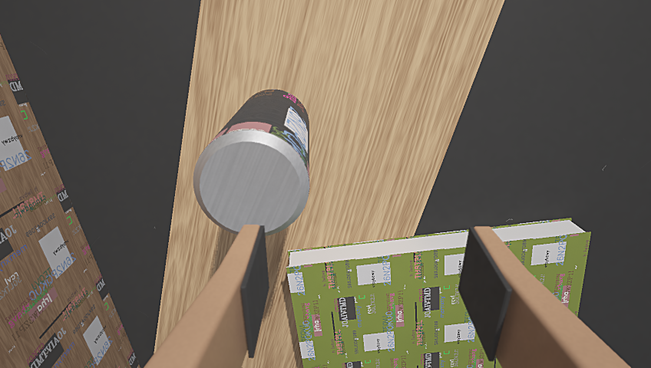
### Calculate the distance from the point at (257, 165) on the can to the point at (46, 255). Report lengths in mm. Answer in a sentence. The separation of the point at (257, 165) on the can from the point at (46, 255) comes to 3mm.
About 758mm, going by the photo. Is 3mm a typo?

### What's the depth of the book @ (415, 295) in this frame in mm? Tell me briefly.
333mm or so.

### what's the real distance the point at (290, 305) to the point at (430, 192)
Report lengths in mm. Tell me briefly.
Estimated: 165mm.

